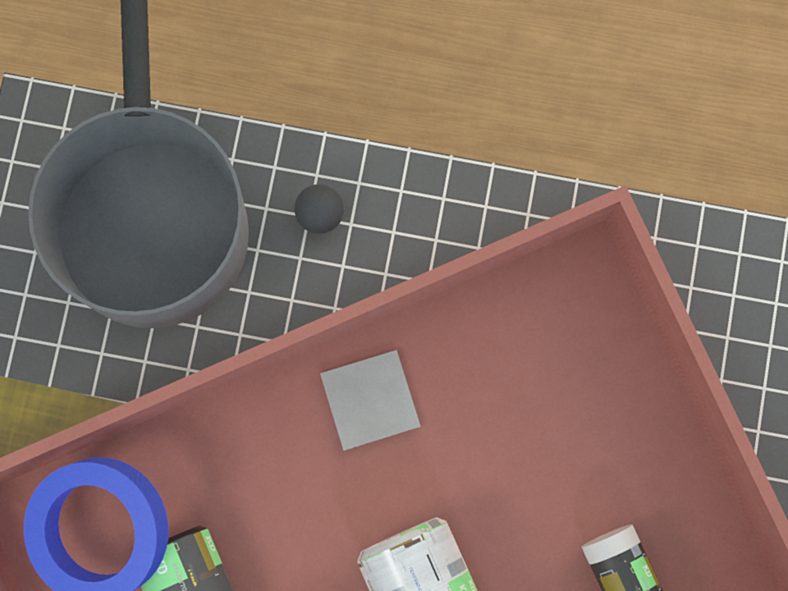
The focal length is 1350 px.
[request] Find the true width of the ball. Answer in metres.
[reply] 0.042
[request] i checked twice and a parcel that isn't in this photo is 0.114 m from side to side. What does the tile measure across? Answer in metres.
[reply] 0.068
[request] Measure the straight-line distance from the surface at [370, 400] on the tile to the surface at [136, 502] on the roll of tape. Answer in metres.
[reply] 0.219
